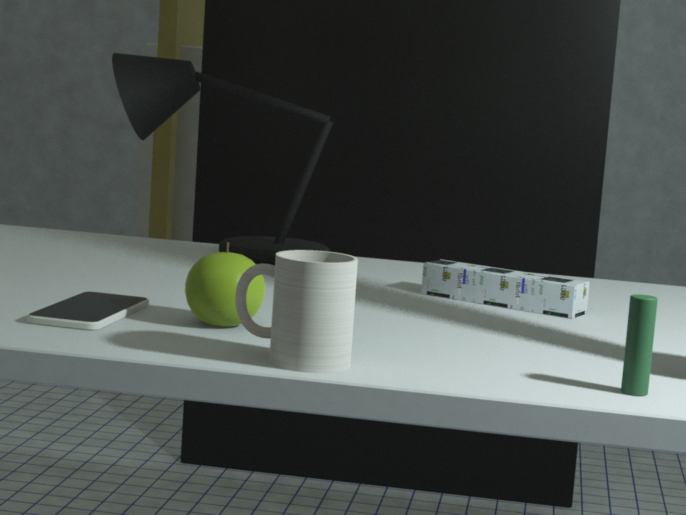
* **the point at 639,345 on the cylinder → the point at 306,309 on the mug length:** 281 mm.
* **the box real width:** 44 mm.
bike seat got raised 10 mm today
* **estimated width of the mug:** 108 mm.
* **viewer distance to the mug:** 1167 mm.
